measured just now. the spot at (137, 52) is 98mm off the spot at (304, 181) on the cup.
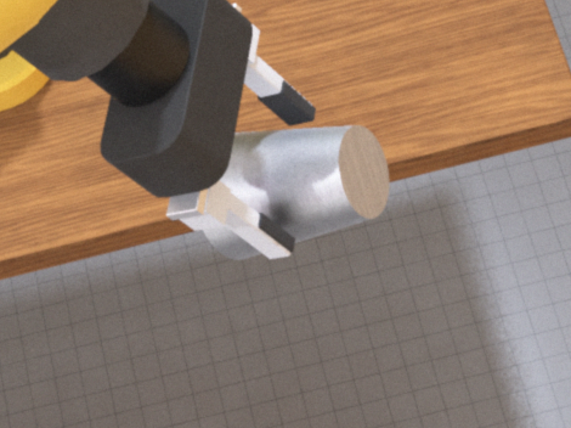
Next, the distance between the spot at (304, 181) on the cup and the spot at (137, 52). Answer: The spot at (304, 181) on the cup and the spot at (137, 52) are 98mm apart.
